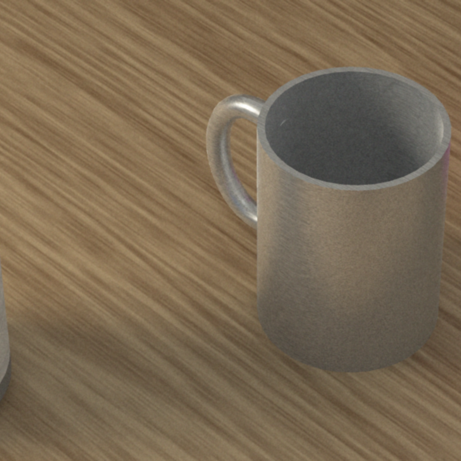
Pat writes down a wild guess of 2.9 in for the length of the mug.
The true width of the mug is 3.1 in.
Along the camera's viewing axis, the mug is 33.7 in out.
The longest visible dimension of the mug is 4.8 in.
